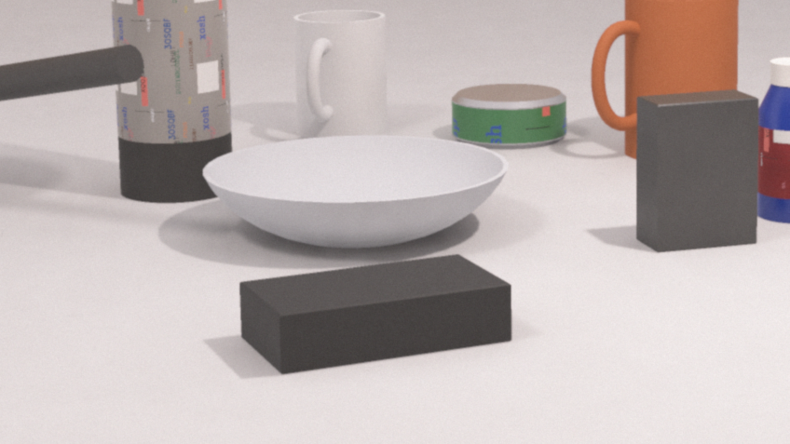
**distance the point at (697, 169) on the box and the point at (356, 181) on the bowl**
around 23.5 centimetres

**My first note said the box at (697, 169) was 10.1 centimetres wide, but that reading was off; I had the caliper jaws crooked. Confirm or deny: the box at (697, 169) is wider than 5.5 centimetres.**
yes

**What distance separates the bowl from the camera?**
around 116.7 centimetres

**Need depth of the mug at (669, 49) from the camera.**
around 124.2 centimetres

